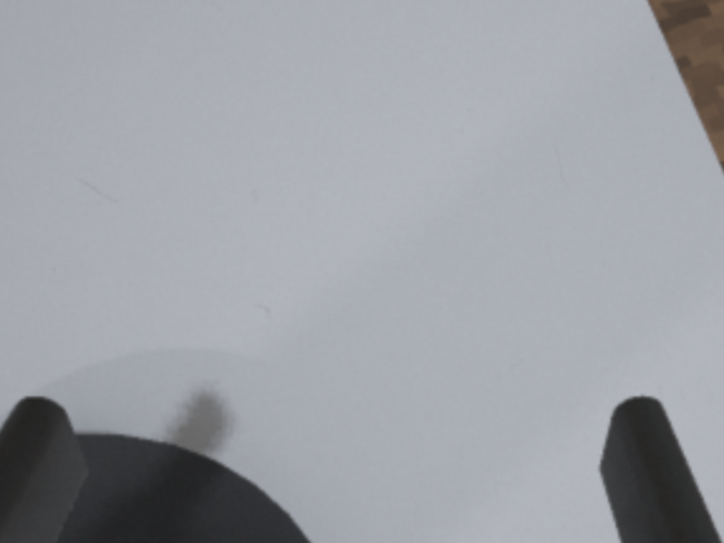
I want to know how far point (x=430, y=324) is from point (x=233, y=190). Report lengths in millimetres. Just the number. 106
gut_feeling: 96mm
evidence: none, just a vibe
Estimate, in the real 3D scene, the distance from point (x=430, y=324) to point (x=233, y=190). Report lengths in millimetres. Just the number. 106
